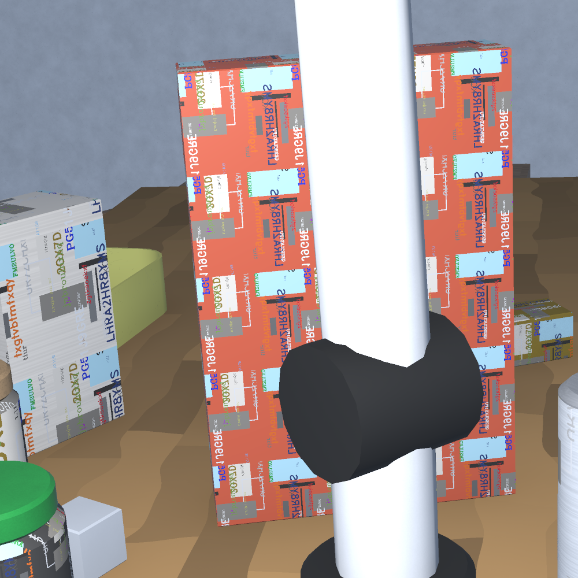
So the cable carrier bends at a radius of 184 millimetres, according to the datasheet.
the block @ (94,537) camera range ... 686 millimetres
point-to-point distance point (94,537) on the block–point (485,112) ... 327 millimetres
